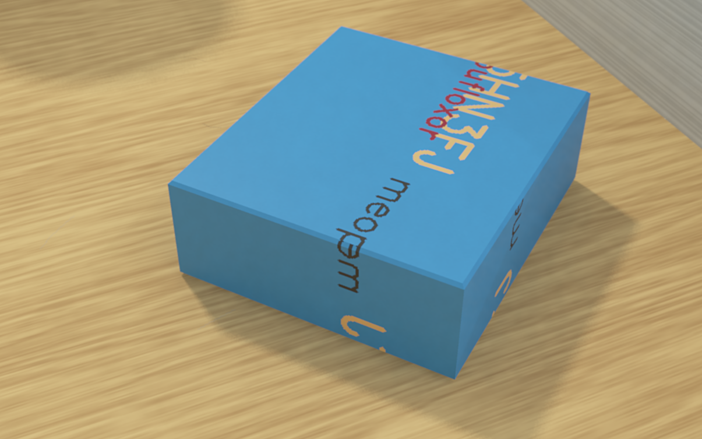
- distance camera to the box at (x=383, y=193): 22.7 cm
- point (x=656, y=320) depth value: 23.8 cm
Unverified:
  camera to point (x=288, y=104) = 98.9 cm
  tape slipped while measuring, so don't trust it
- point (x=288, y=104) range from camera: 25.5 cm
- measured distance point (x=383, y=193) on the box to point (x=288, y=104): 4.3 cm
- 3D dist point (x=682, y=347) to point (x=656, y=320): 0.9 cm
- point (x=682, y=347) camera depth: 23.1 cm
